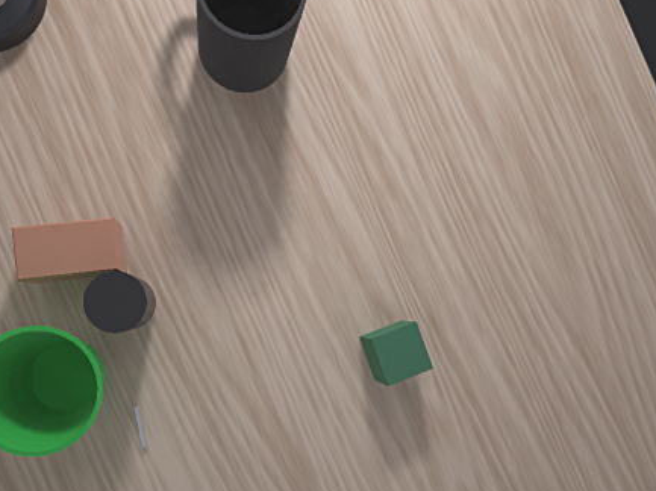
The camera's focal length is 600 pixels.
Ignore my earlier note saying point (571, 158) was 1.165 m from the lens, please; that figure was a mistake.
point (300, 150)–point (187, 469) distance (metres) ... 0.253
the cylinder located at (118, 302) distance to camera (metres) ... 0.361
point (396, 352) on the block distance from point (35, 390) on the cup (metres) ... 0.257
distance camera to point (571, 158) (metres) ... 0.508
